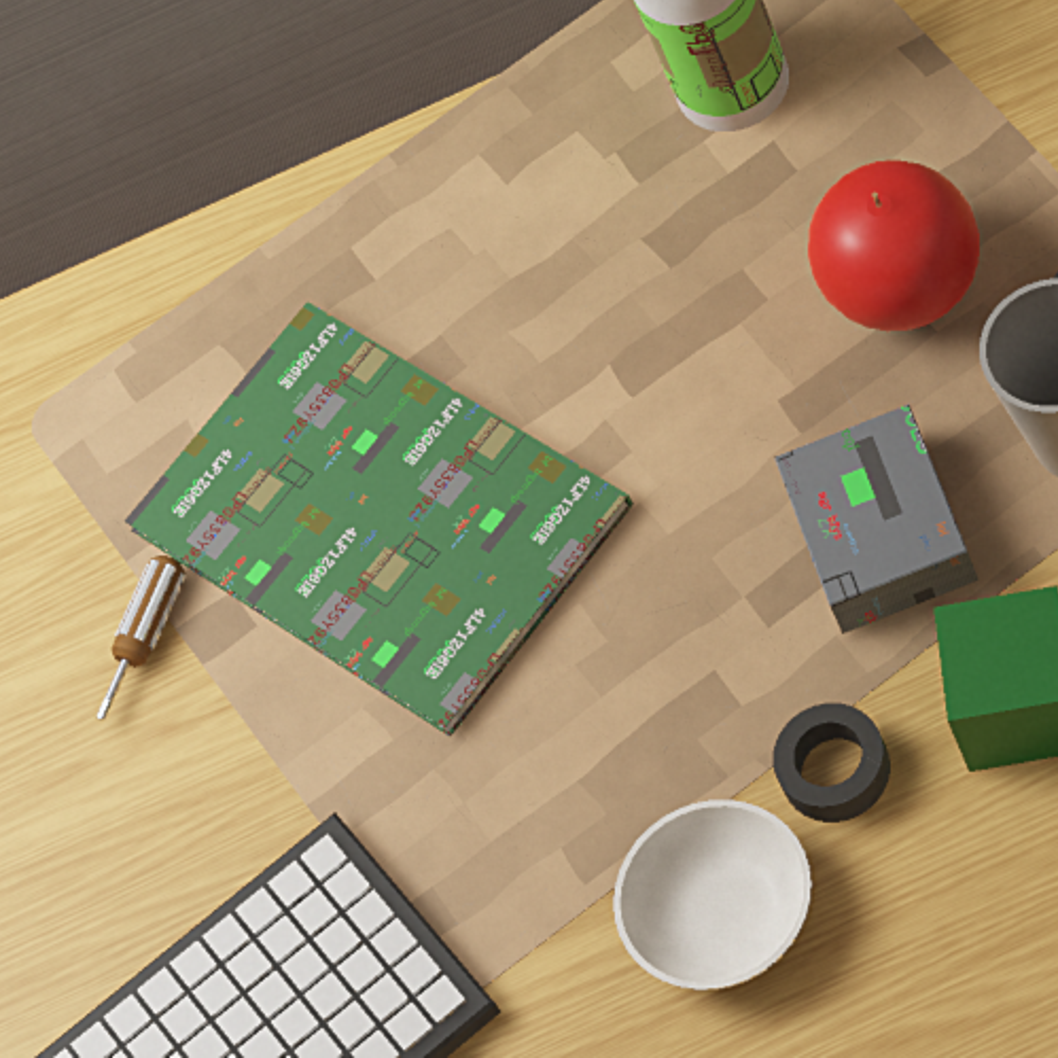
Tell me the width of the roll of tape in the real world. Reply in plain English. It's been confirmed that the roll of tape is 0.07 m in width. The physical width of the roll of tape comes out to 0.07 m.
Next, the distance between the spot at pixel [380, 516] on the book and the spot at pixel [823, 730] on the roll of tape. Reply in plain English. The vector from the spot at pixel [380, 516] on the book to the spot at pixel [823, 730] on the roll of tape has a length of 0.36 m.
